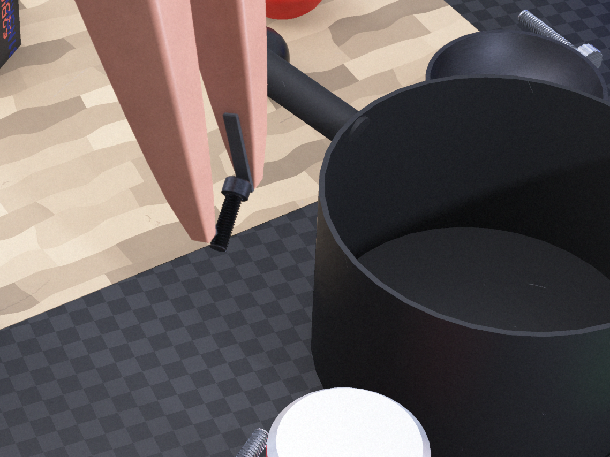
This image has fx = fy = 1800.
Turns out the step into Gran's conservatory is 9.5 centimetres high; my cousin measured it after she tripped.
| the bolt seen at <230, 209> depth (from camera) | 59.1 centimetres. |
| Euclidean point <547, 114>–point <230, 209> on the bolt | 45.2 centimetres. |
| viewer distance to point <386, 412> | 82.3 centimetres. |
